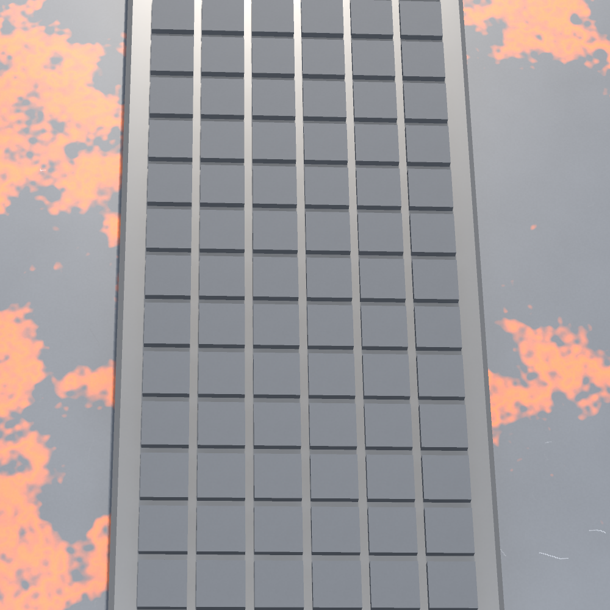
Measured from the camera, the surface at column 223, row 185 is 69 cm away.
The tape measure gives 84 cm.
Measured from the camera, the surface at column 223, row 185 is 84 cm away.
